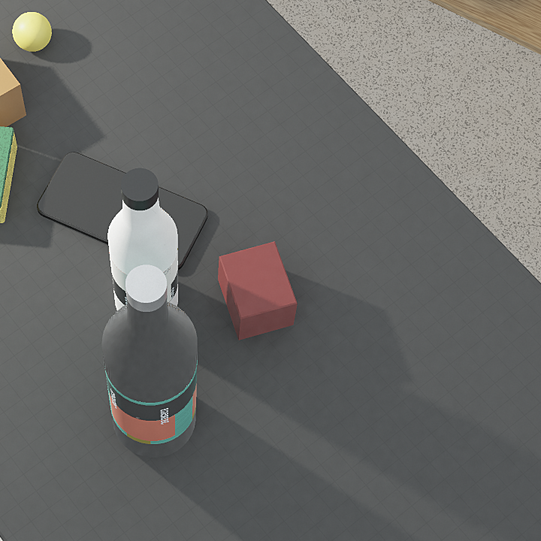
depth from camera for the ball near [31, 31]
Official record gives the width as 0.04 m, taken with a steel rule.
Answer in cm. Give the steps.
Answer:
True size ~ 4.0 cm (your figure)
Endpoints: (13, 31), (51, 31)
Size in the image = 51 - 13 = 38 px
Focal length ~ 1410 px
Depth = focal length * true size / size in the image = 1410 * 4.0 / 38 = 148.4 cm
